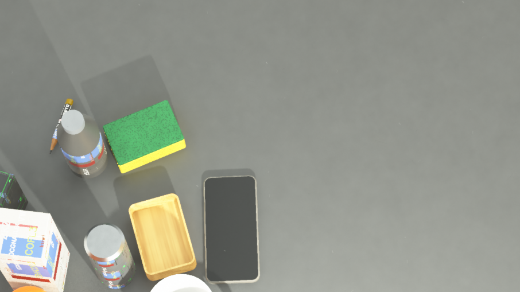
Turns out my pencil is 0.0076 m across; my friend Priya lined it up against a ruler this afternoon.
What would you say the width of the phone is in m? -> around 0.07 m
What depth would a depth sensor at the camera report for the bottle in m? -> around 2.23 m
